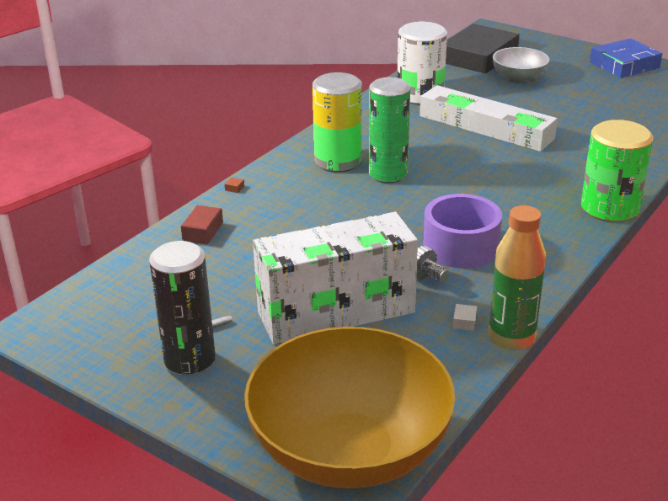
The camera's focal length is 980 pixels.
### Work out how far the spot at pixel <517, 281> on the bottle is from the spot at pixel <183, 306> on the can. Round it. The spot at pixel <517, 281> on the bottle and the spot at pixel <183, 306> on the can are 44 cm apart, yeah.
Using the given value, 44 cm.

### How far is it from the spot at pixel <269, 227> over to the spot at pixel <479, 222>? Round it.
I get 35 cm.

